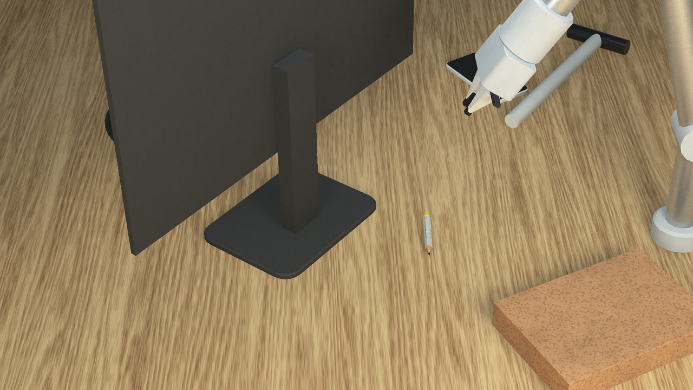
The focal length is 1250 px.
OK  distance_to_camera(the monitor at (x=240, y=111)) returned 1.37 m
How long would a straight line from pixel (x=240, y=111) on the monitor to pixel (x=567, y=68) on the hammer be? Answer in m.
0.61

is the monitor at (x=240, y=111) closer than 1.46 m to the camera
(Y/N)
Y.

